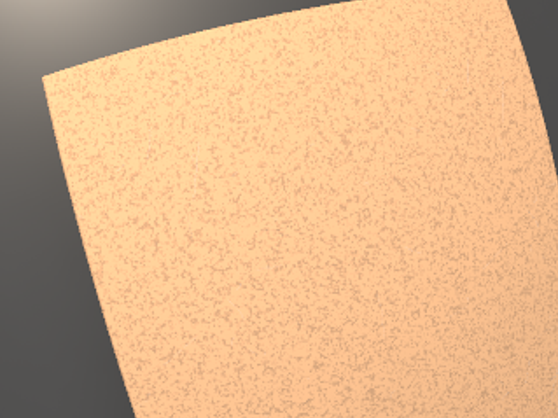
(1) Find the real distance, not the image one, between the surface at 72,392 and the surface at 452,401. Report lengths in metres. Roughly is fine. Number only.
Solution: 0.16
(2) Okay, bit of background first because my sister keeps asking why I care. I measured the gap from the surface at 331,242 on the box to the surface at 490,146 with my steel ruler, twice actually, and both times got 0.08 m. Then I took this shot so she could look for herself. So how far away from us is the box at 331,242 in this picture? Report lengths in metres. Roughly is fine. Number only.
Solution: 0.19
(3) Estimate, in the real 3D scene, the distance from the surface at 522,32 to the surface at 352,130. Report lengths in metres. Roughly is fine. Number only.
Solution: 0.12
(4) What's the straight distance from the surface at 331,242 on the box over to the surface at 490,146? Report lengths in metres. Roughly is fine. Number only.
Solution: 0.08
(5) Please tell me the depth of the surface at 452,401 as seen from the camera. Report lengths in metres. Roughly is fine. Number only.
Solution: 0.2
